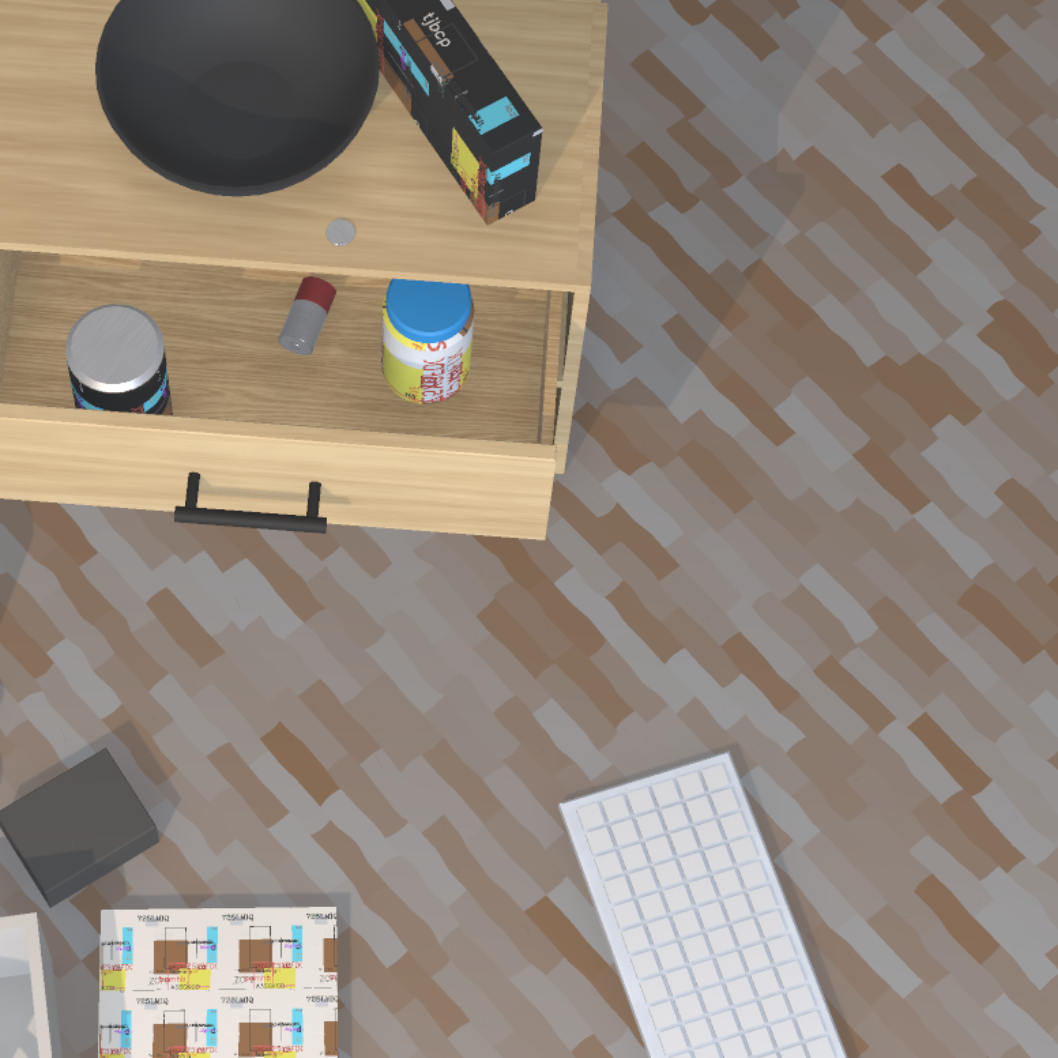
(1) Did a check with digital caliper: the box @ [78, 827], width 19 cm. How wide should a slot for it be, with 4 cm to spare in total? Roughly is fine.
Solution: Going by the figure you gave, it's 23 cm.
